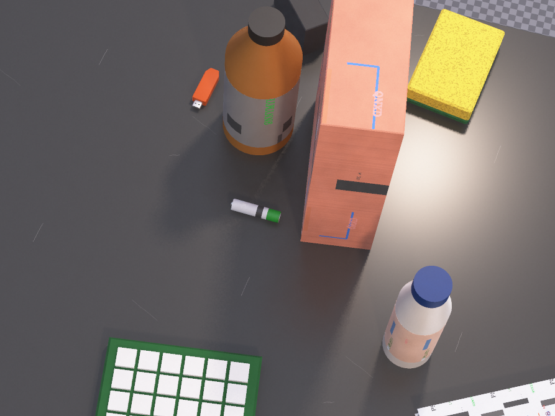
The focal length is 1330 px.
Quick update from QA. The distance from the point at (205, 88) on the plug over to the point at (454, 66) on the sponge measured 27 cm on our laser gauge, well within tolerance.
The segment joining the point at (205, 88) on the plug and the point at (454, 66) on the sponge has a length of 27 cm.
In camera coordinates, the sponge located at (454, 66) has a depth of 143.6 cm.
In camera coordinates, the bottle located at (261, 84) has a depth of 128.1 cm.
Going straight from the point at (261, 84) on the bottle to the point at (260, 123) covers 7.3 cm.
